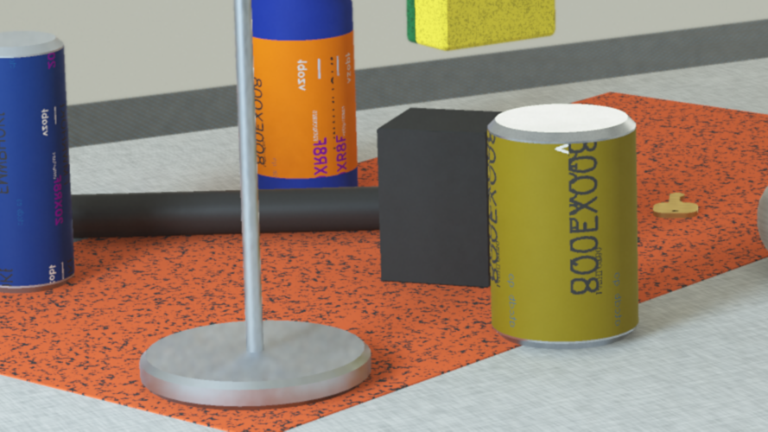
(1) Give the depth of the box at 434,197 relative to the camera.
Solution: It's about 5.8 feet away.
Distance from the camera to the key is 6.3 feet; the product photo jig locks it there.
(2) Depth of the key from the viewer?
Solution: The answer is 6.3 feet.
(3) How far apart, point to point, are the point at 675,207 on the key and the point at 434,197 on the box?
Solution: I get 0.7 feet.
